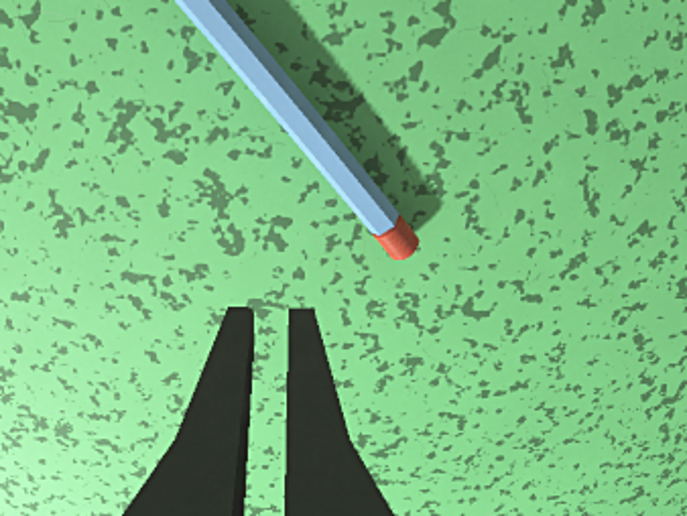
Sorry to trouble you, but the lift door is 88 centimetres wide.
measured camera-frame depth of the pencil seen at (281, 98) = 19 centimetres
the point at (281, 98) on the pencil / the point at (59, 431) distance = 17 centimetres
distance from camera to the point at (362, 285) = 24 centimetres
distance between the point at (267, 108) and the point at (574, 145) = 10 centimetres
